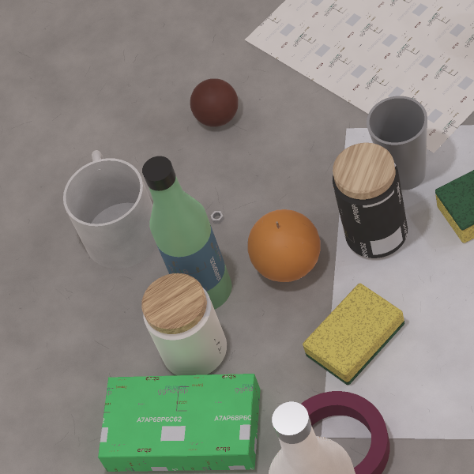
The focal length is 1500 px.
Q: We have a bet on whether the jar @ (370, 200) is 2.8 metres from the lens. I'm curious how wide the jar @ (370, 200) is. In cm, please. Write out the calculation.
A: Depth ≈ 156.3 cm
Edge pixels: (338, 205), (401, 195)
Size in the image = sqrt((401 - 338)^2 + (205 - 195)^2) = 64 px
Physical size = depth * size in the image / focal length = 156.3 * 64 / 1500 = 6.7 cm
